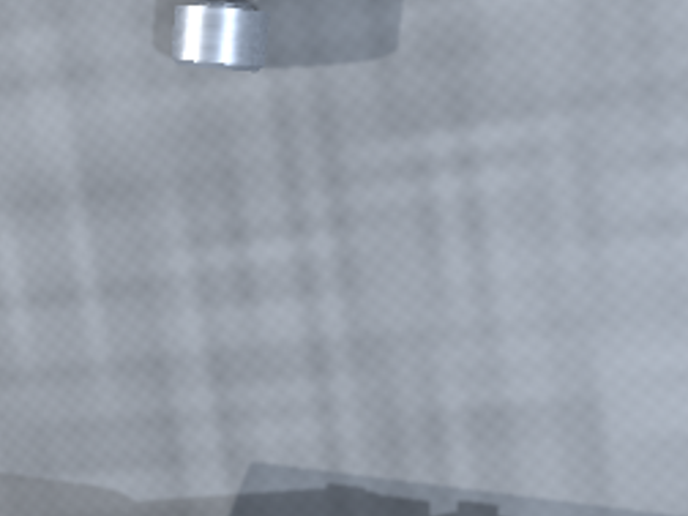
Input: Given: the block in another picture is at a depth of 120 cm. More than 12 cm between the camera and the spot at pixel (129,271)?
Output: yes
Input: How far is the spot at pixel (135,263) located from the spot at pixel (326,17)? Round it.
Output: 4 cm
